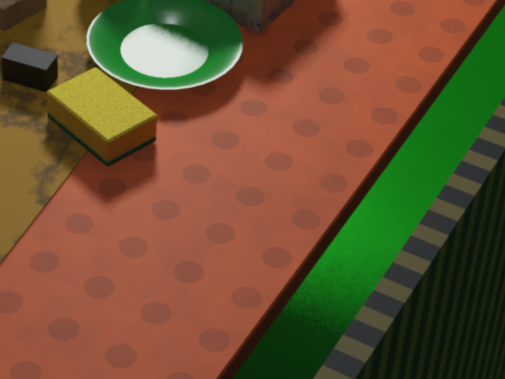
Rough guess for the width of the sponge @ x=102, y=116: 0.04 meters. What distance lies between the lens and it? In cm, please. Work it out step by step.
Real size ~ 6.8 cm
Endpoints: (78, 143), (123, 89)
Size in the image = sqrt((123 - 78)**2 + (143 - 89)**2) = 70 px
Focal length ~ 1620 px
Distance = focal length * real size / size in the image = 1620 * 6.8 / 70 = 157.4 cm
